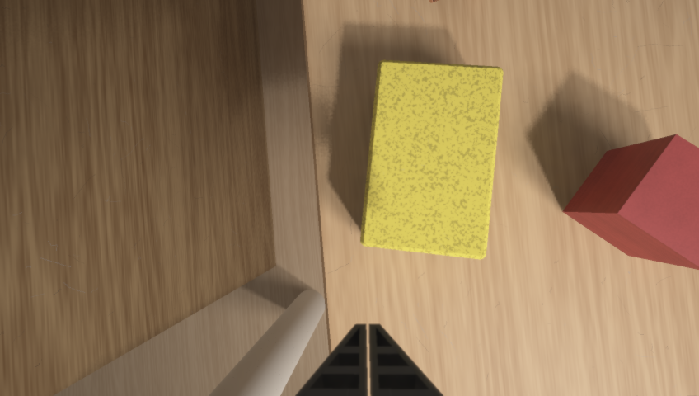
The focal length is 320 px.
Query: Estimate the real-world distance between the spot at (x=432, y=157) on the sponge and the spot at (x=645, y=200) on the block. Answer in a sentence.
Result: The spot at (x=432, y=157) on the sponge and the spot at (x=645, y=200) on the block are 9.7cm apart.
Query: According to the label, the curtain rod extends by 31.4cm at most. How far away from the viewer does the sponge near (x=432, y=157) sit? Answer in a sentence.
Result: The depth of the sponge near (x=432, y=157) is 16.1cm.
